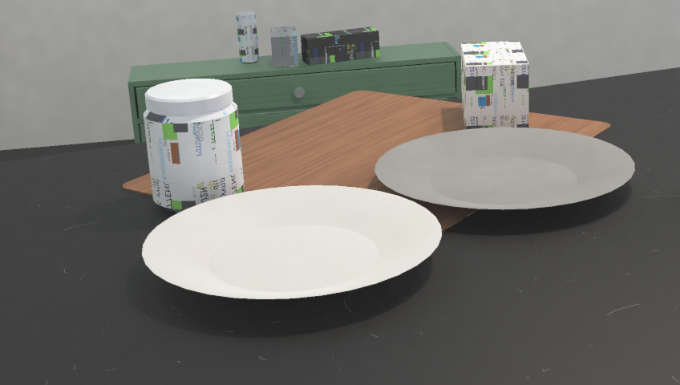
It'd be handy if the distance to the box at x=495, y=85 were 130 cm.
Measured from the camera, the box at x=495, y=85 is 116.5 cm away.
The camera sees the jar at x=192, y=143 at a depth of 97.9 cm.
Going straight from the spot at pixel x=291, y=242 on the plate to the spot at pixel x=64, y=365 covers 23.4 cm.
